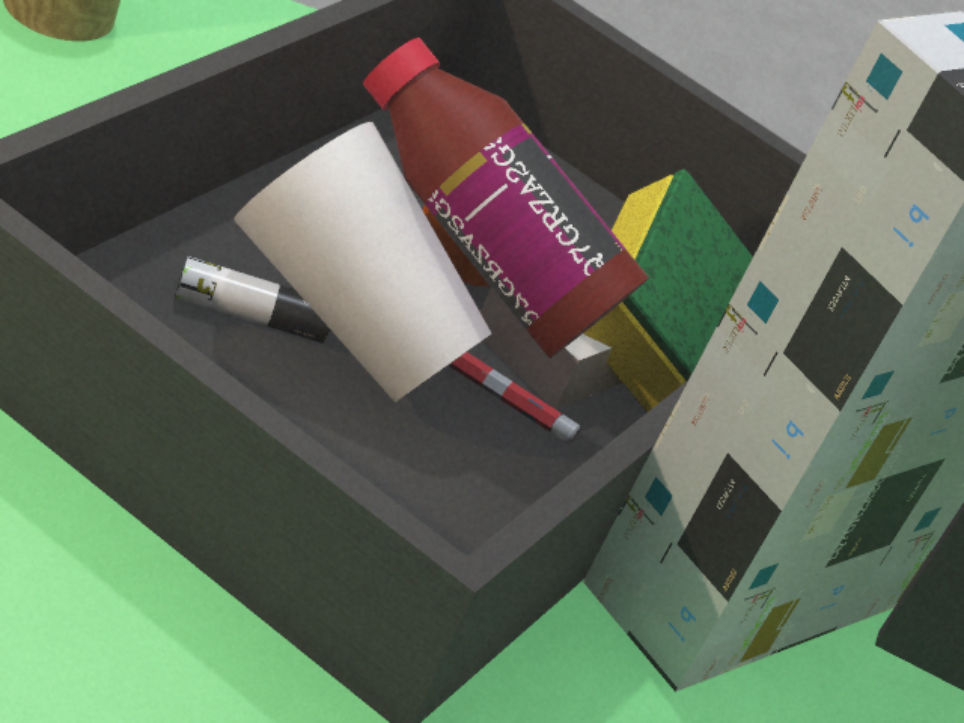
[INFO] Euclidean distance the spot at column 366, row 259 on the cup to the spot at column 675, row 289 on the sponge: 152 mm.
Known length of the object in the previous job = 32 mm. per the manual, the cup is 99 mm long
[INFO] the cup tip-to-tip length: 99 mm.
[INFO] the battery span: 61 mm.
